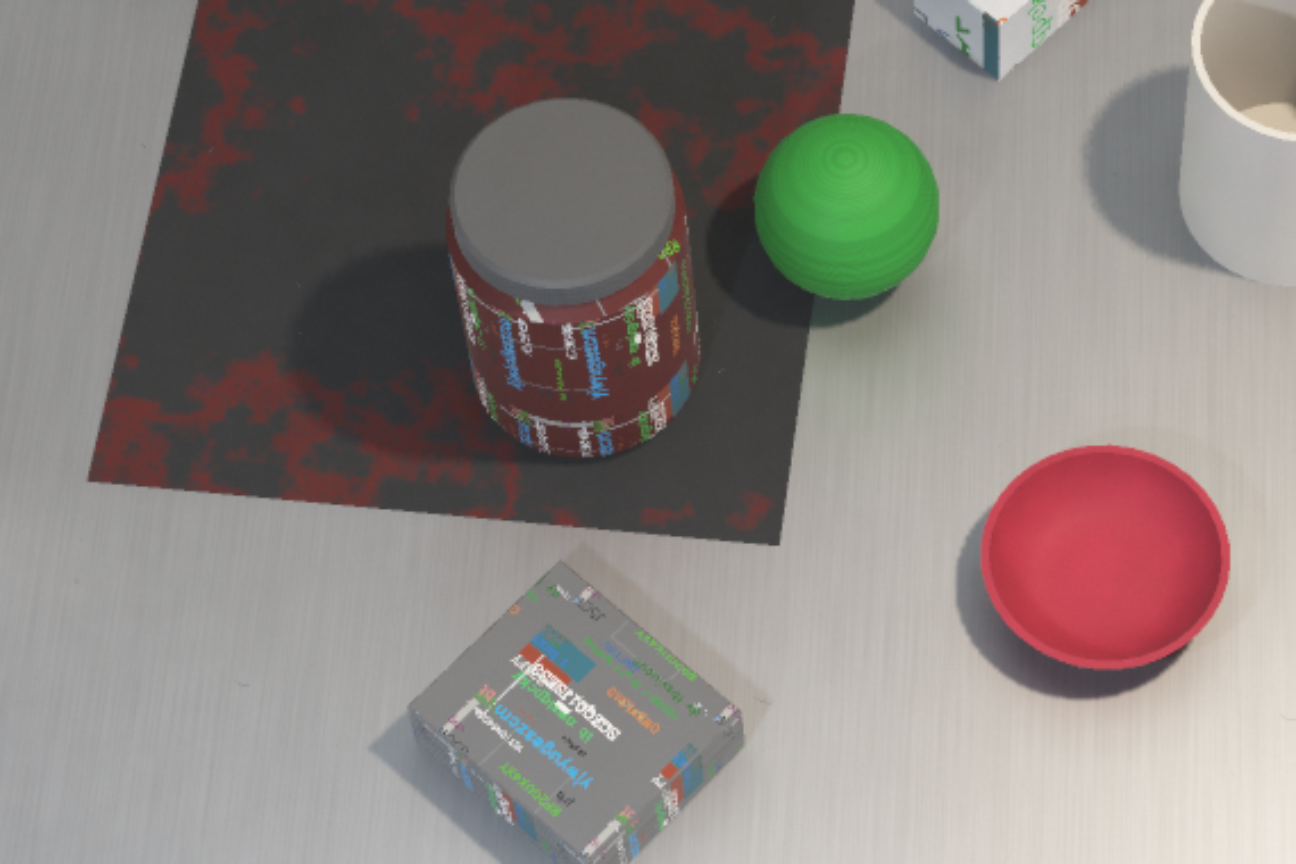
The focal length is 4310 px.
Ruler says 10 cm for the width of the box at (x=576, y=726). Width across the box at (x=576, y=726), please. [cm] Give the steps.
True size = 10.0 cm (given)
No estimate is needed, so the answer is 10.0 cm.
